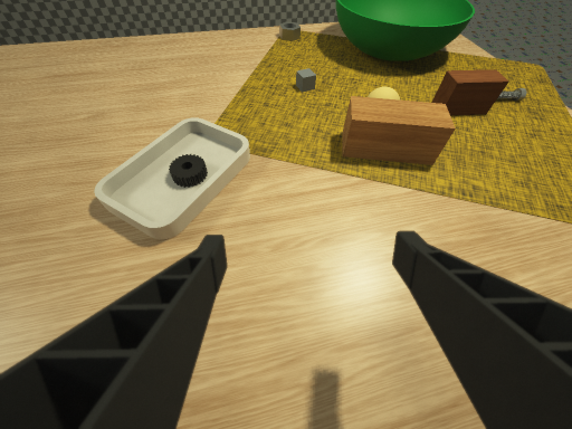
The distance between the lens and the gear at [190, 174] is 0.25 meters.
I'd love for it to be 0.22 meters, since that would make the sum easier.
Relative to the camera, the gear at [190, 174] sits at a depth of 0.25 meters.
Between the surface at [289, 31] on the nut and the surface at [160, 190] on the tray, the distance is 0.36 meters.
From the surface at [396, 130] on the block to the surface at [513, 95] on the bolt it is 0.23 meters.
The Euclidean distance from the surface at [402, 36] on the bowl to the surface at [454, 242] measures 0.28 meters.
